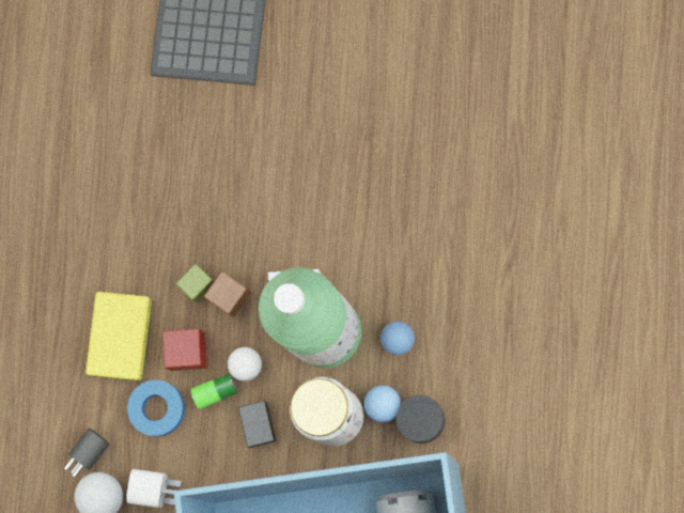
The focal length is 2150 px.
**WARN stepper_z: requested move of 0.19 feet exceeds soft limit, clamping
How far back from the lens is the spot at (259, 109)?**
Around 8.6 feet

